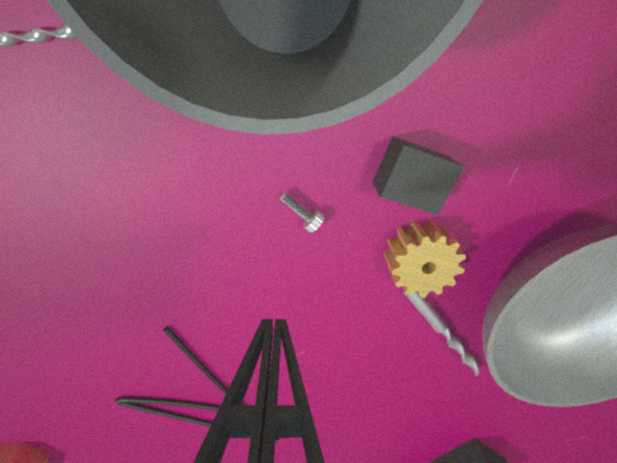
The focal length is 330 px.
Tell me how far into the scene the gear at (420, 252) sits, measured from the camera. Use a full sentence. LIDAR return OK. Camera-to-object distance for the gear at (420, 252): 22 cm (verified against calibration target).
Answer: Measured from the camera, the gear at (420, 252) is 22 cm away.
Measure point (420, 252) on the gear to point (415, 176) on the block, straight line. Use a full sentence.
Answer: Going straight from point (420, 252) on the gear to point (415, 176) on the block covers 5.4 cm.
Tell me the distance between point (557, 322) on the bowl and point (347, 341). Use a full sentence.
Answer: A straight line from point (557, 322) on the bowl to point (347, 341) would be 17.4 cm long.
